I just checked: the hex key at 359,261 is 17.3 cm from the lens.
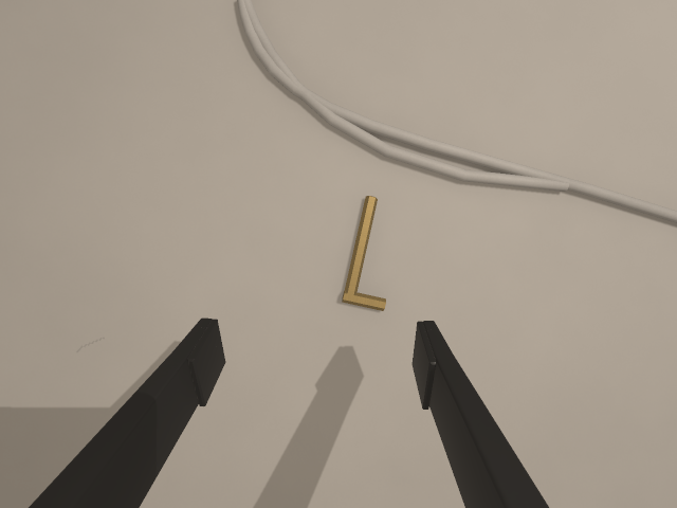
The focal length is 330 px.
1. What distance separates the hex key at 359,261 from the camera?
17.3 cm
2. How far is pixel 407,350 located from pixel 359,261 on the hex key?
approximately 5.5 cm
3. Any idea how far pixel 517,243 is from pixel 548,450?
approximately 11.4 cm
